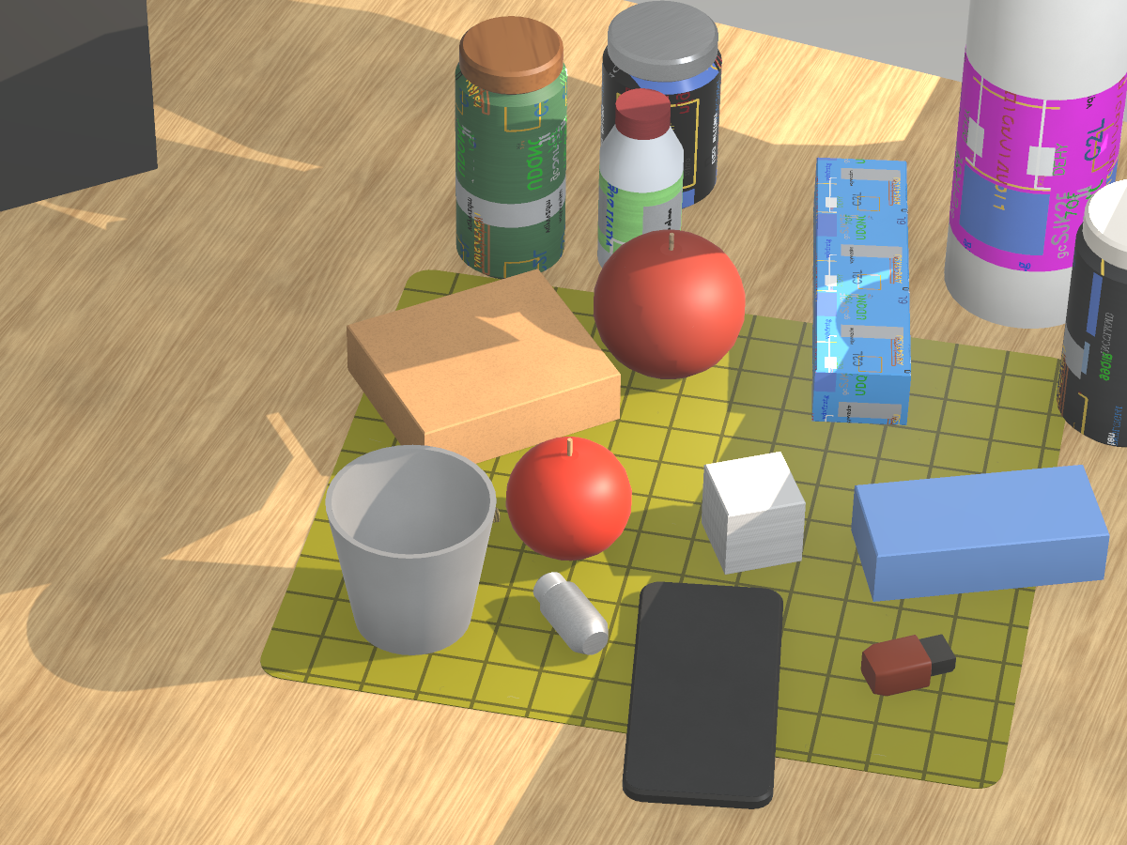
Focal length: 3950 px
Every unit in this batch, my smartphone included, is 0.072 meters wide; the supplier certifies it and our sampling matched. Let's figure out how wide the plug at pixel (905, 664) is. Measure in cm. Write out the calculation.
Distance from the camera ≈ 195.7 cm
Edge pixels: (902, 638), (914, 689)
Apparent span = √((914 − 902)² + (689 − 638)²) = 52 px
True span = distance from the camera × apparent span / focal length = 195.7 × 52 / 3950 = 2.6 cm
